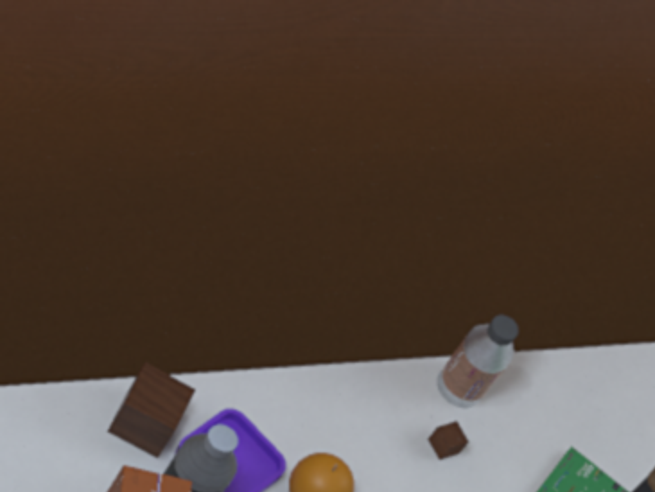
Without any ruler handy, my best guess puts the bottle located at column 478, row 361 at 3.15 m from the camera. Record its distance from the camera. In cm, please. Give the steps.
True span ≈ 5.1 cm
Endpoints: (459, 345), (498, 374)
Span in the image = sqrt((498 - 459)^2 + (374 - 345)^2) = 49 px
Focal length ≈ 2930 px
Depth = focal length * true span / span in the image = 2930 * 5.1 / 49 = 305.0 cm
